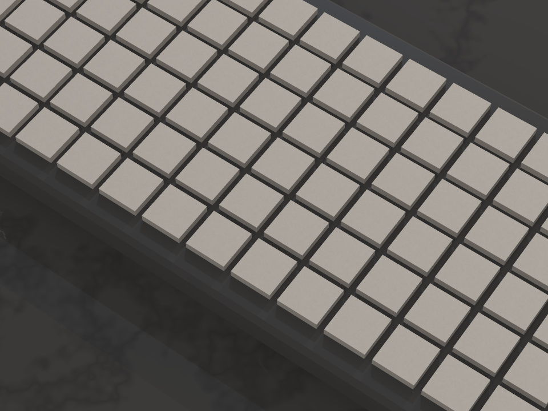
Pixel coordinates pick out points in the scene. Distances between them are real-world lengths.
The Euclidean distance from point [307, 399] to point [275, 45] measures 5.4 inches.
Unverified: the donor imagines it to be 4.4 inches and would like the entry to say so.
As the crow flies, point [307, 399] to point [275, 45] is 5.4 inches.
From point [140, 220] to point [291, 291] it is 2.4 inches.
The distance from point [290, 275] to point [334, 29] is 4.2 inches.
